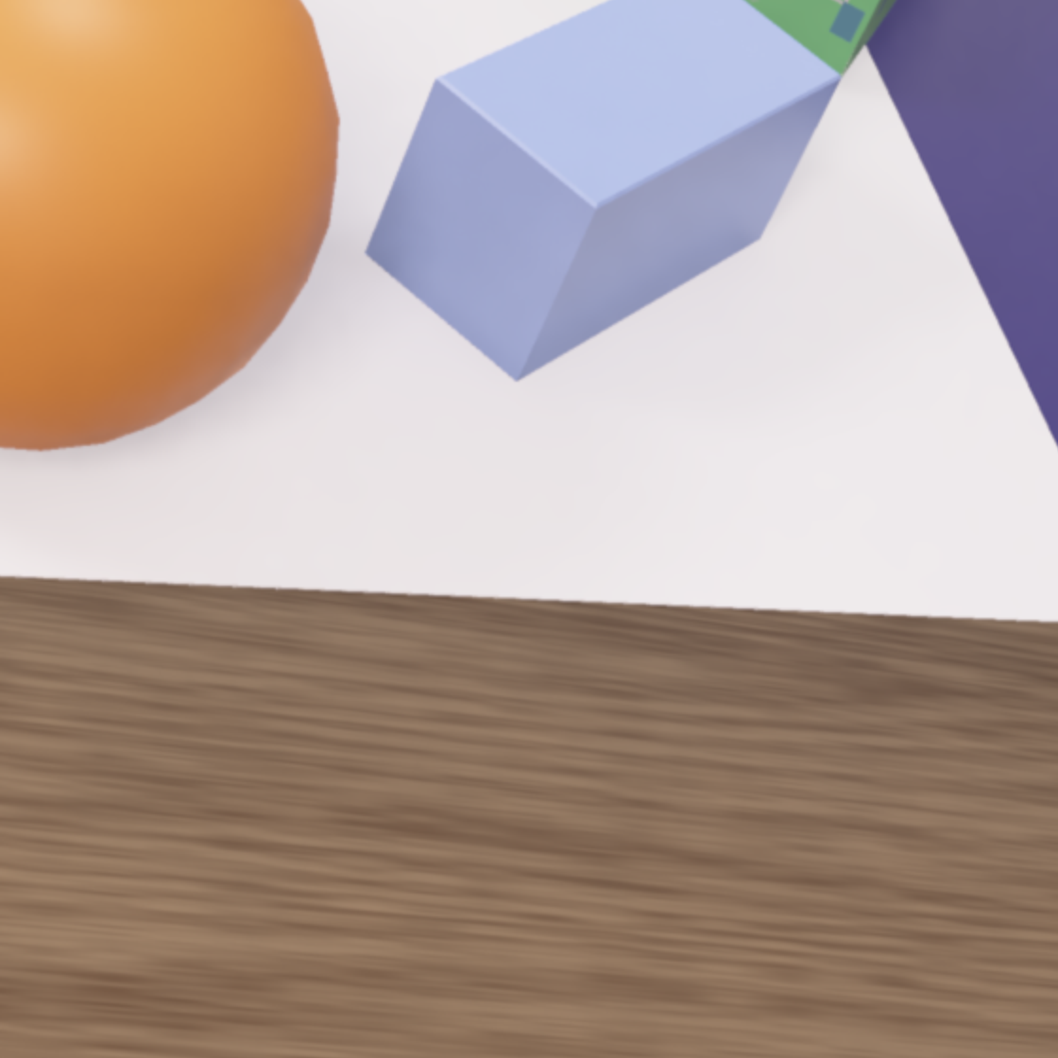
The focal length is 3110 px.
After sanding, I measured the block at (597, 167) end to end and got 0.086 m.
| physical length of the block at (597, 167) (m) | 0.086 |
